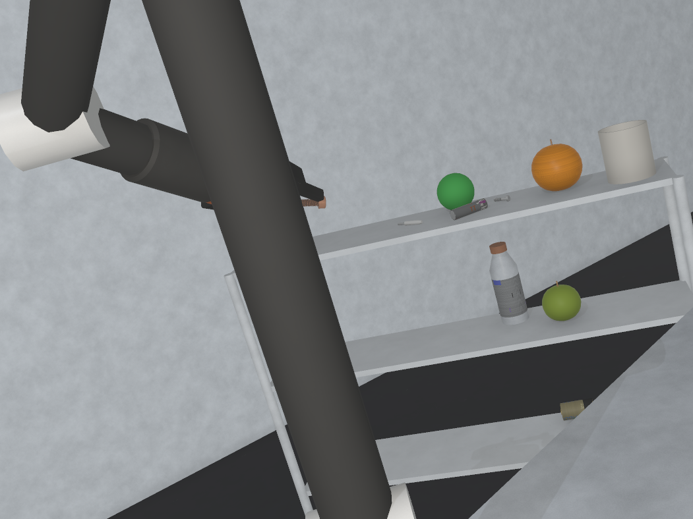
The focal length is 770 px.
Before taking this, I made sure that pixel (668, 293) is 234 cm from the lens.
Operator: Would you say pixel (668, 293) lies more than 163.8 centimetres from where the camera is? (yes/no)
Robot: Yes.
